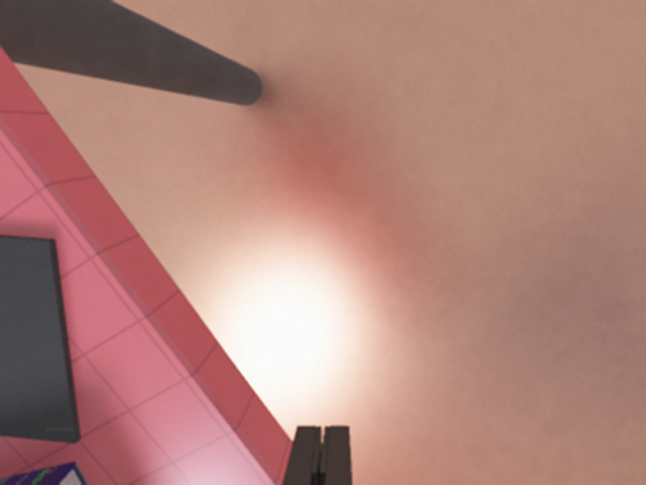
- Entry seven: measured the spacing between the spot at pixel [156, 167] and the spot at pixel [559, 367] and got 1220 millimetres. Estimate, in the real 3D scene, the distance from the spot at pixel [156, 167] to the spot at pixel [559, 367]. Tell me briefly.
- 1220 millimetres, going by the figure you gave.
